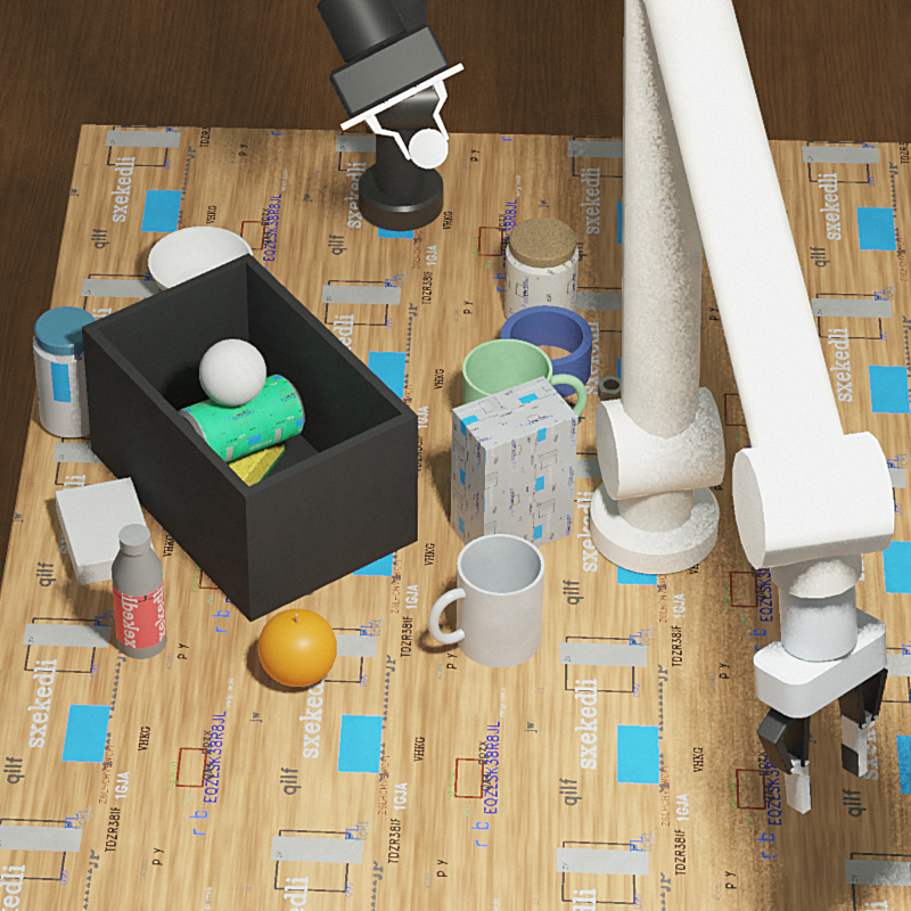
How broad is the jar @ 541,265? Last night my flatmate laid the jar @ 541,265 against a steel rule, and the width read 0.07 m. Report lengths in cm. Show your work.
Real span ≈ 7.0 cm, as given
There's nothing to calculate: the width is 7.0 cm.
